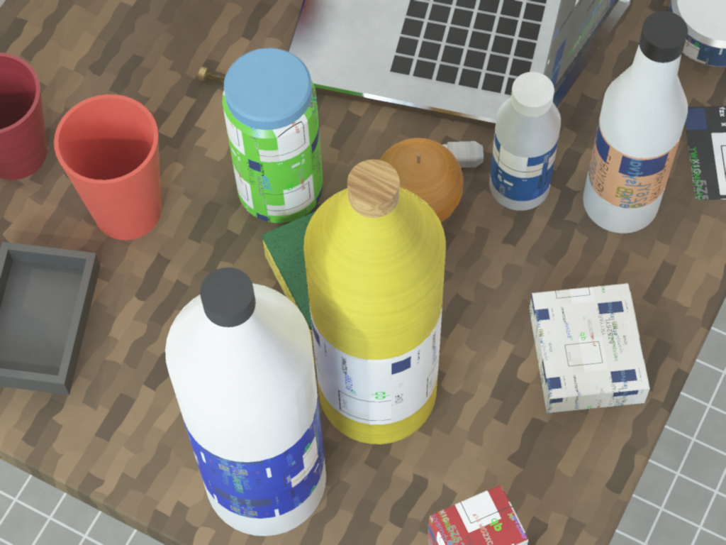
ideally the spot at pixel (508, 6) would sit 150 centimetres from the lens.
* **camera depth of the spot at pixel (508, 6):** 134.6 centimetres
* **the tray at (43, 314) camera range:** 123.7 centimetres
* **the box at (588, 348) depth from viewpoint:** 118.9 centimetres
